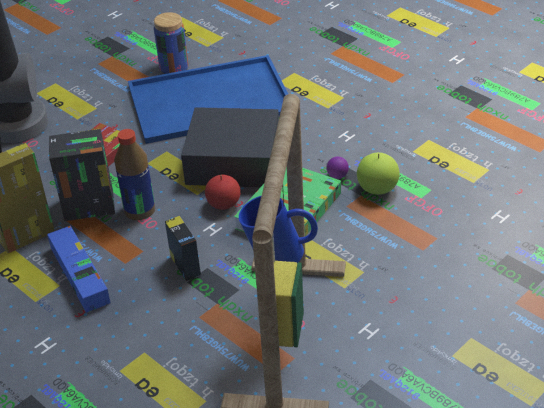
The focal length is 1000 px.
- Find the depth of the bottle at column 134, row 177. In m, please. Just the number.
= 1.77
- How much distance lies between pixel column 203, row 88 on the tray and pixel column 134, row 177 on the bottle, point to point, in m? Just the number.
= 0.44
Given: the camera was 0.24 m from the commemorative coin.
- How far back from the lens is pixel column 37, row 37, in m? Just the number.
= 2.34
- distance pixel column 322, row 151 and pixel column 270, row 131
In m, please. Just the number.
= 0.13
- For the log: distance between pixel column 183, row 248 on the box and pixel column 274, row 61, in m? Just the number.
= 0.7
